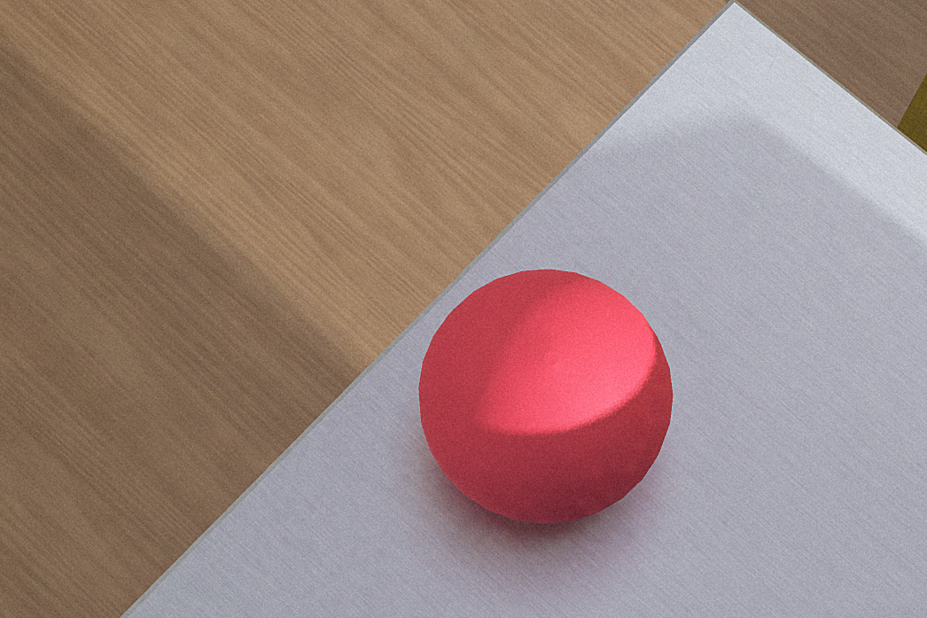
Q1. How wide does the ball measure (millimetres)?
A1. 68 millimetres

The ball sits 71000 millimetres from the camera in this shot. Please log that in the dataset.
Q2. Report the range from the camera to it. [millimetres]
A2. Roughly 447 millimetres. The 71000 millimetres figure must have the wrong number or unit.

